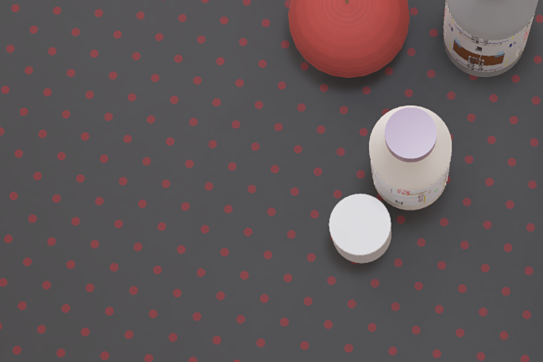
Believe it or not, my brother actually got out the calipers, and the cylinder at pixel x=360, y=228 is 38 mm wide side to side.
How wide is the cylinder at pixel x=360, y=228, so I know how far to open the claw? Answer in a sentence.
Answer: The answer is 38 mm.
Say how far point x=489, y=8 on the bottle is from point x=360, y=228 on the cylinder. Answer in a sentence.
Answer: I get 167 mm.
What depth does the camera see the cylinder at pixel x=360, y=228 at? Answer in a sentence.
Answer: It's 987 mm away.
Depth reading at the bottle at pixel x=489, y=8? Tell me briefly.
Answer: Depth: 927 mm.
